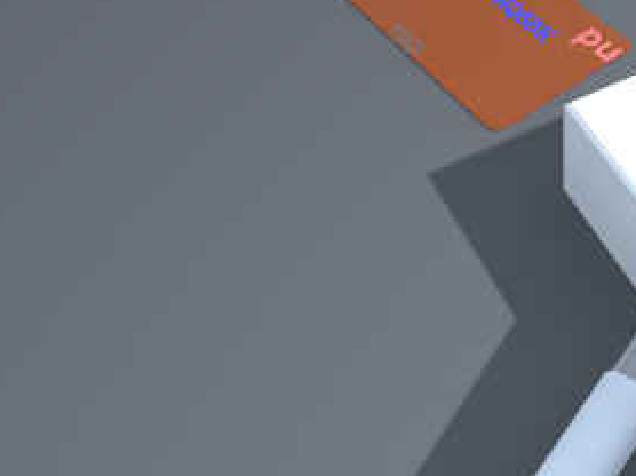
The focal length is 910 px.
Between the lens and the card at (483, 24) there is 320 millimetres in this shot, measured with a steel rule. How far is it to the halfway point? 160 millimetres
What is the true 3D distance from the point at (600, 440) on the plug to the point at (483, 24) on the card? around 169 millimetres
